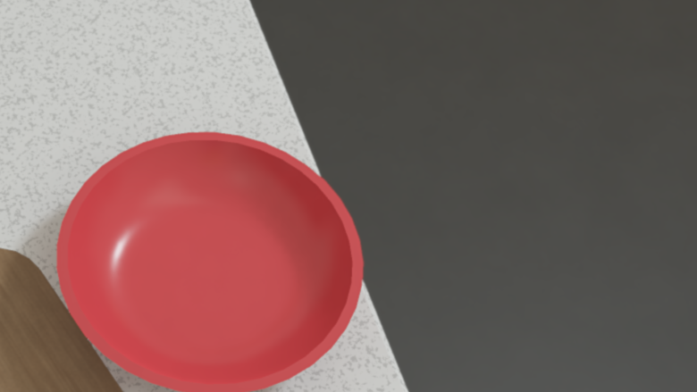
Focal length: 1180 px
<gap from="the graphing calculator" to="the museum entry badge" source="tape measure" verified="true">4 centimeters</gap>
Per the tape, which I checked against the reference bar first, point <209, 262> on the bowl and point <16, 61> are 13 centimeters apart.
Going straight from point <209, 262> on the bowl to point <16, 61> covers 13 centimeters.
